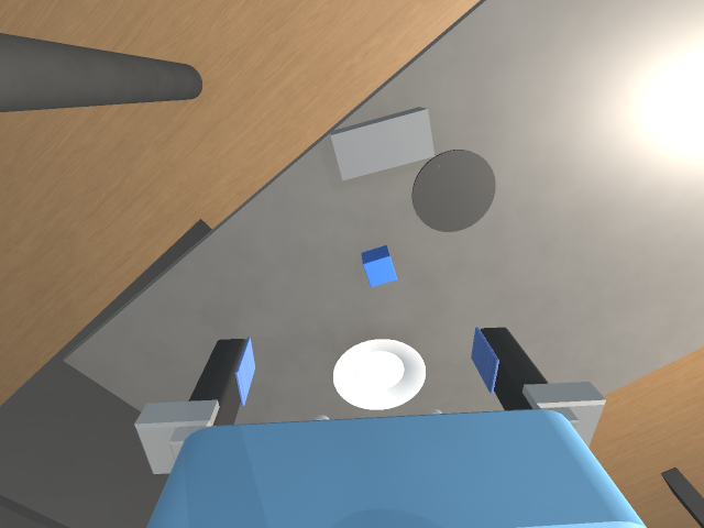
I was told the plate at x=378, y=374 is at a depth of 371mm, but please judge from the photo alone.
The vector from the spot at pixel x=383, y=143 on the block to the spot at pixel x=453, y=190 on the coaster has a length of 119mm.
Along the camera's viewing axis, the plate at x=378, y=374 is 563mm out.
